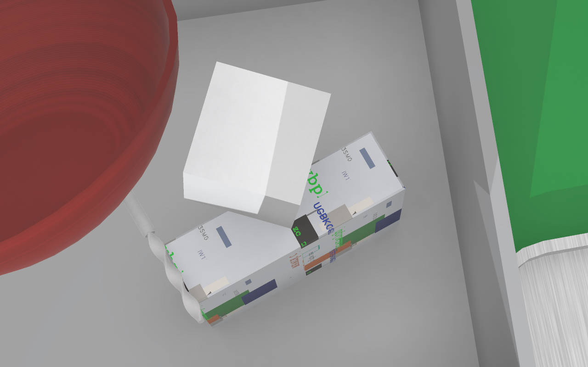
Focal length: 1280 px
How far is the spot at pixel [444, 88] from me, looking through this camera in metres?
0.529 m

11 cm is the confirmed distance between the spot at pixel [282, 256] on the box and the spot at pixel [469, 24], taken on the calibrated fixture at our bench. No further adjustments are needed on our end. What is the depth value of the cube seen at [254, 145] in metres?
0.444 m

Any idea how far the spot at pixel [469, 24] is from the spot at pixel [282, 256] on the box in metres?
0.11 m

